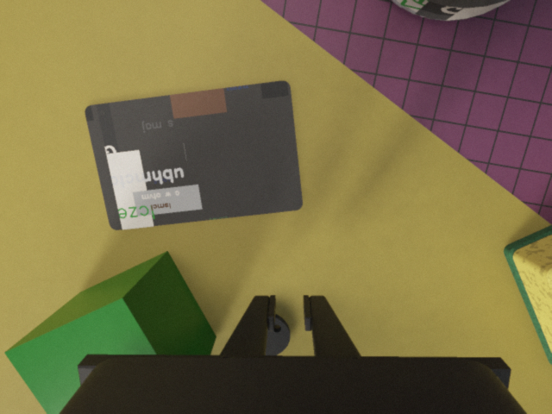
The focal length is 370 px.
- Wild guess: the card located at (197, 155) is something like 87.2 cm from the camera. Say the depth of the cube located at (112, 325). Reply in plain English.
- About 12.2 cm from the camera.
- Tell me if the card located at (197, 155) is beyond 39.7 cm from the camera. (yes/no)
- No.
